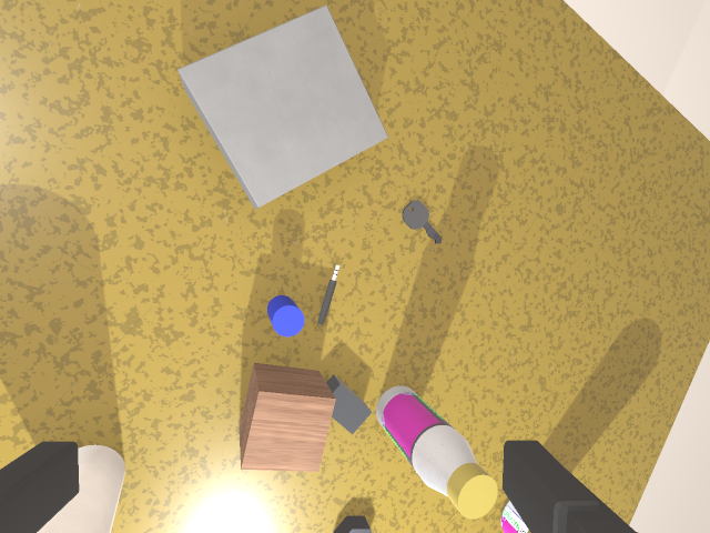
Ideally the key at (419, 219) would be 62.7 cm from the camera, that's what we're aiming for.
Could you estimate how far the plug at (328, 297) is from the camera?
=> 32.4 cm
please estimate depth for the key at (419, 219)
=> 34.6 cm
